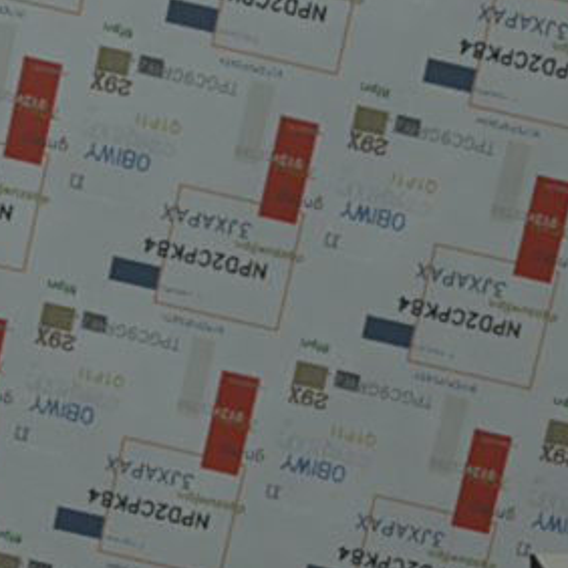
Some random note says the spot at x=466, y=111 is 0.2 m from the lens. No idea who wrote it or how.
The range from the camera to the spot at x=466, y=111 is 0.175 m.
